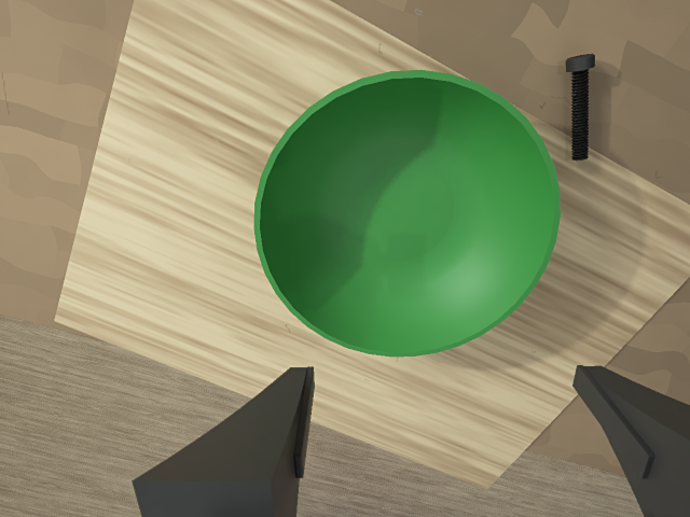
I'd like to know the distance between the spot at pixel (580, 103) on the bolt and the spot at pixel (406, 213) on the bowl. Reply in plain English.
Measured in 3D, the distance from the spot at pixel (580, 103) on the bolt to the spot at pixel (406, 213) on the bowl is 10.1 centimetres.

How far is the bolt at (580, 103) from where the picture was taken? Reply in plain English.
The scene depth at the bolt at (580, 103) is 21.4 centimetres.

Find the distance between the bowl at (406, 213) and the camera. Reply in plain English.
The camera is separated from the bowl at (406, 213) by 24.6 centimetres.

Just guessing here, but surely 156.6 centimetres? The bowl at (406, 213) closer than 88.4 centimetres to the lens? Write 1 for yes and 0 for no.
1

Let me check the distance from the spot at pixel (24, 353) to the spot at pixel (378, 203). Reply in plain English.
The segment joining the spot at pixel (24, 353) and the spot at pixel (378, 203) has a length of 169.5 centimetres.

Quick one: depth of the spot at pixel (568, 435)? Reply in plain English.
The camera sees the spot at pixel (568, 435) at a depth of 32 centimetres.

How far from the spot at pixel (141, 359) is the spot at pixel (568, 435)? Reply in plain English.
The Euclidean distance from the spot at pixel (568, 435) to the spot at pixel (141, 359) measures 144.9 centimetres.

